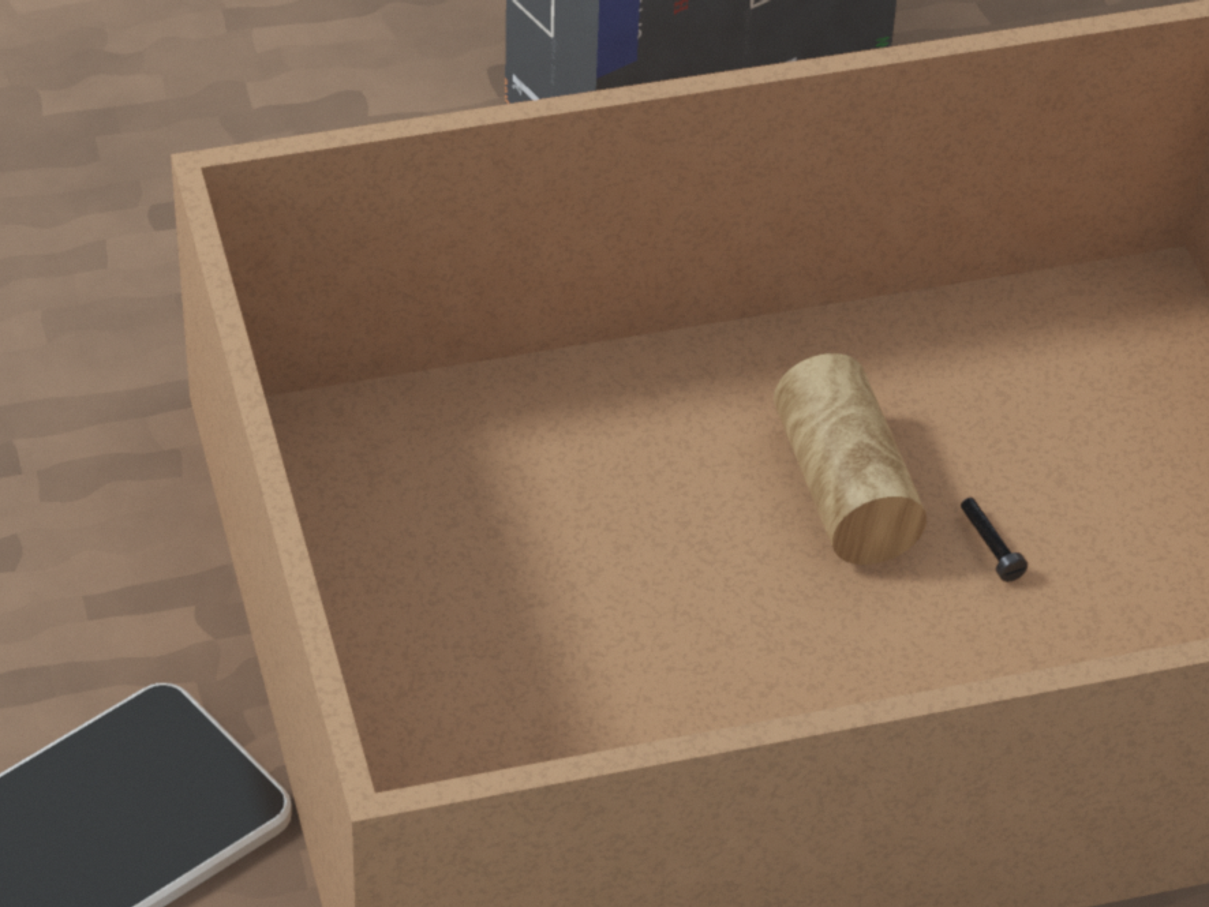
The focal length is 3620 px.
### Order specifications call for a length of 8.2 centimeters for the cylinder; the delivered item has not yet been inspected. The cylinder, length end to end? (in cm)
8

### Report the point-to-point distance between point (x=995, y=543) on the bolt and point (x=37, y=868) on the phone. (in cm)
35.9

